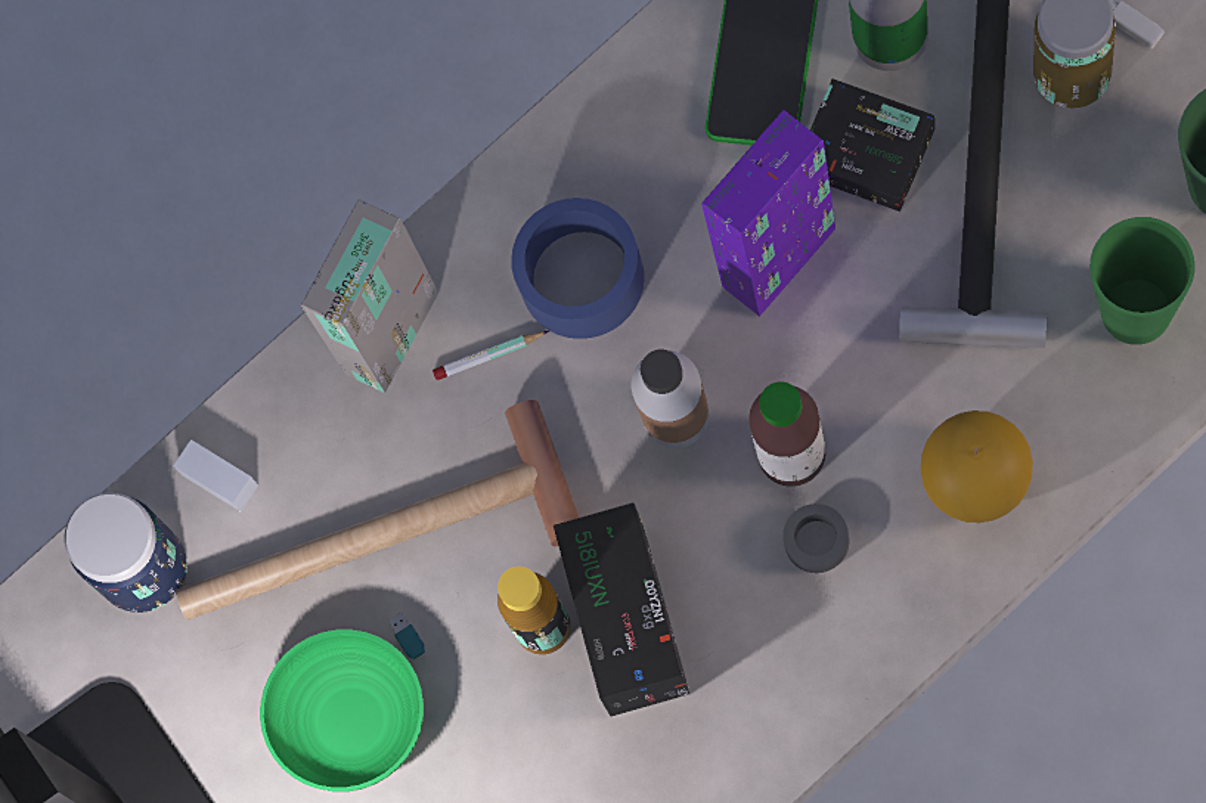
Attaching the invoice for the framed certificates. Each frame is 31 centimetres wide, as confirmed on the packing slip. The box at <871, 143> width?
9 centimetres.
